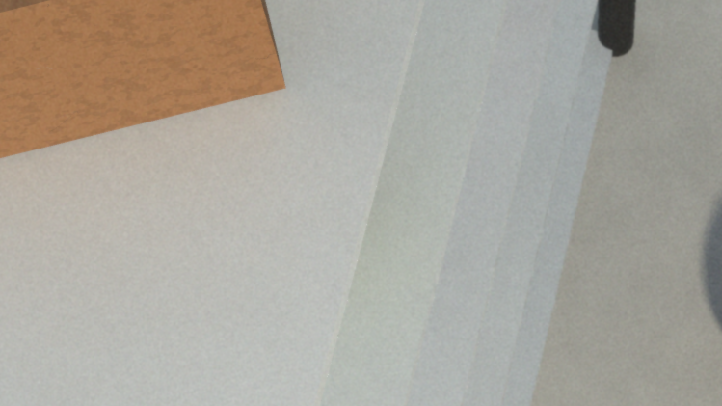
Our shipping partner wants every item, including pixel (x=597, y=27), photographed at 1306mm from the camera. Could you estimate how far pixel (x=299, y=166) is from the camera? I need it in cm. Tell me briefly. Measured from the camera, pixel (x=299, y=166) is 48.7 centimeters away.
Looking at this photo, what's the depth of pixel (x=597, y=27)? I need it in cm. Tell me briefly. The distance between the lens and pixel (x=597, y=27) is 106.7 centimeters.
